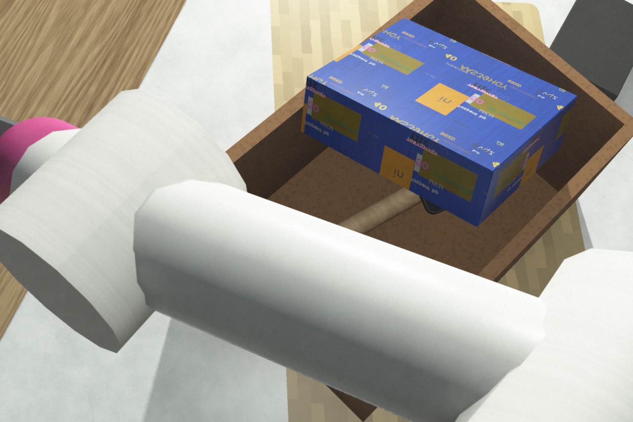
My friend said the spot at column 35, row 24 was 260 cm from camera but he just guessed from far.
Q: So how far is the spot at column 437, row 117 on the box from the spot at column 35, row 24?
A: 149.5 cm
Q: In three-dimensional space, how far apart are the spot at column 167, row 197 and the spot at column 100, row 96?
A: 166.2 cm
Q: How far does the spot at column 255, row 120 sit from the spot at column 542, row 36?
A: 39.7 cm
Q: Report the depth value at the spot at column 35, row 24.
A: 208.6 cm
